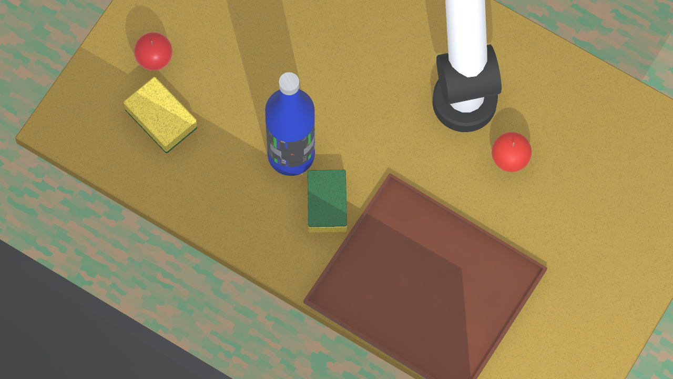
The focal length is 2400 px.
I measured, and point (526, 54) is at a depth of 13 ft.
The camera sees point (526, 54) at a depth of 13 ft.
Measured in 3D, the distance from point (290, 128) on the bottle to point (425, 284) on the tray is 1 ft.
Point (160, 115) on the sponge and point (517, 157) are 2 ft apart.
